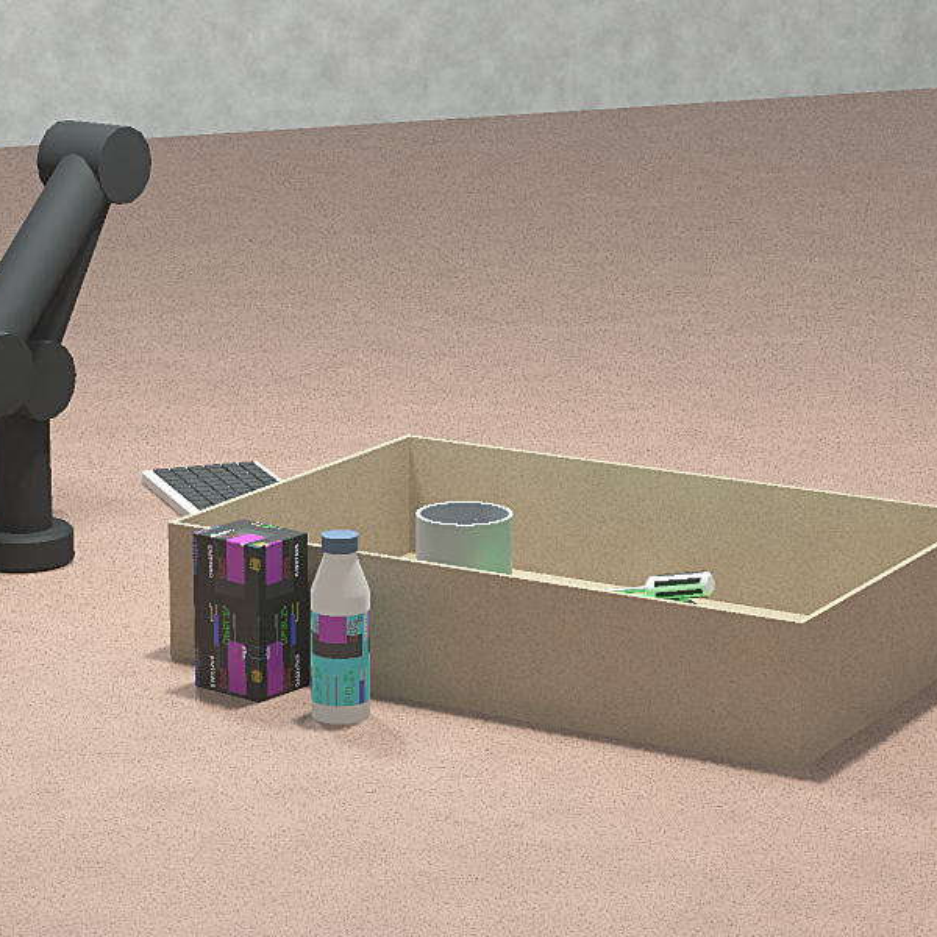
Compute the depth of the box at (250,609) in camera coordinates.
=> Around 2.63 m
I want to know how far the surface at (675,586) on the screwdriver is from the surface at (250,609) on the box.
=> Around 0.41 m
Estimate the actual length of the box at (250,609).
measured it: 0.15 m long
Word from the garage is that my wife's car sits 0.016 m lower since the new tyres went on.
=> 0.15 m
